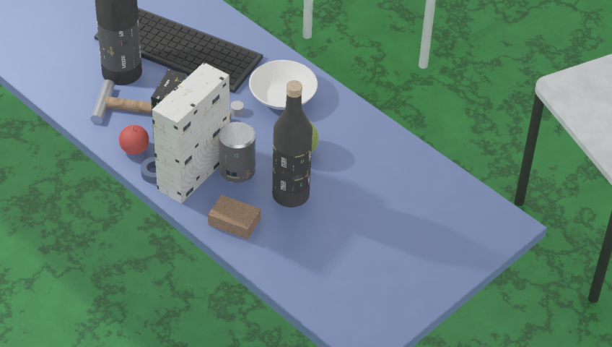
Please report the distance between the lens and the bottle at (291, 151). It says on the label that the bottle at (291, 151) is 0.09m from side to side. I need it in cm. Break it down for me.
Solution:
Real size = 9.0 cm (given)
Edges: (273, 143), (311, 144)
Size in the image = √((311 − 273)² + (144 − 143)²) = 38 px
Focal length ≈ 1480 px
Distance = focal length × real size ÷ size in the image = 1480 × 9.0 ÷ 38 = 350.5 cm
